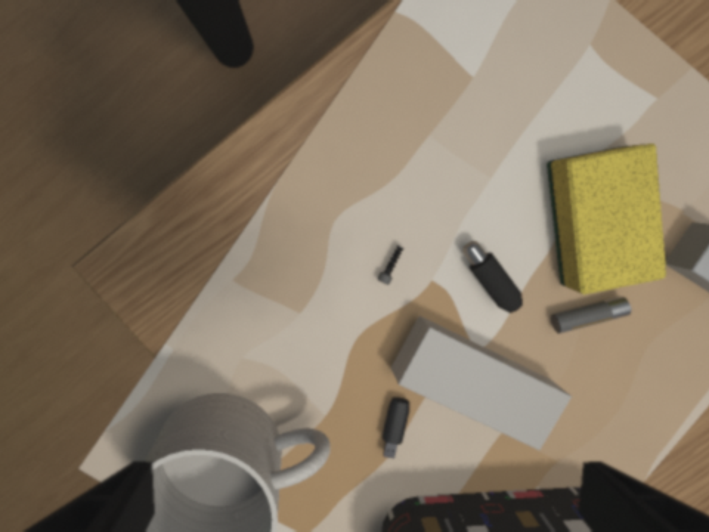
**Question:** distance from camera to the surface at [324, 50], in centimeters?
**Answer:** 114.2 cm

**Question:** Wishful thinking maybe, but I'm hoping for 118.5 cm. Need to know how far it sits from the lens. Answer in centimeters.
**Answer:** 114.2 cm

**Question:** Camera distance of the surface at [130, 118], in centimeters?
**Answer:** 112.2 cm

